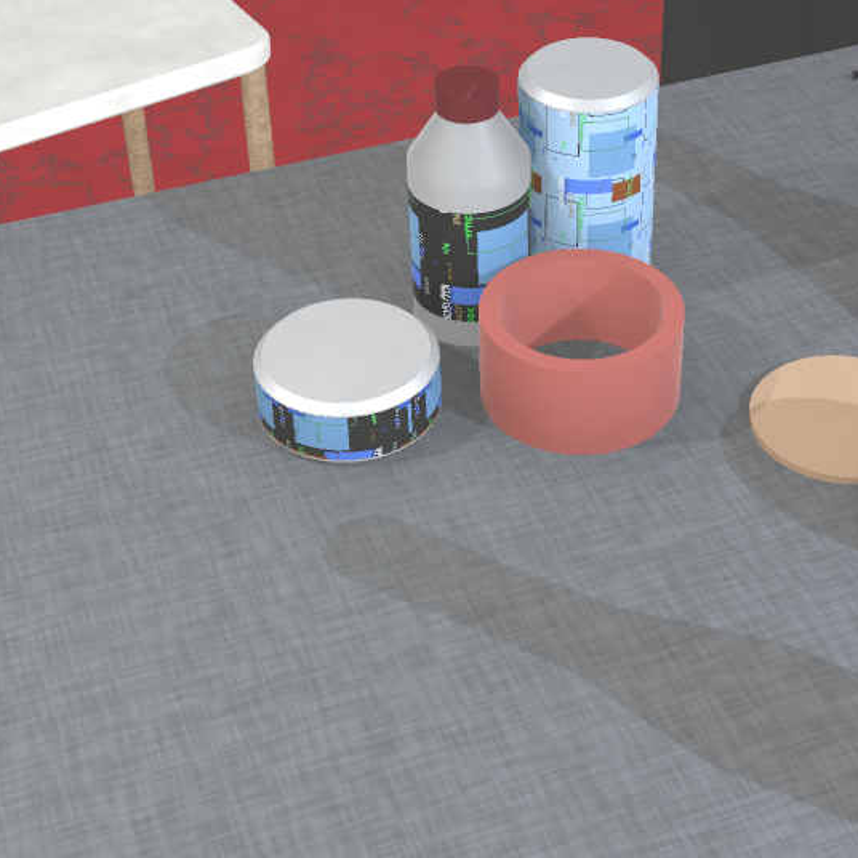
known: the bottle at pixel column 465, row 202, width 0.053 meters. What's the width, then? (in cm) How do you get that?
Actual size = 5.3 cm, as given
So the width is 5.3 cm.
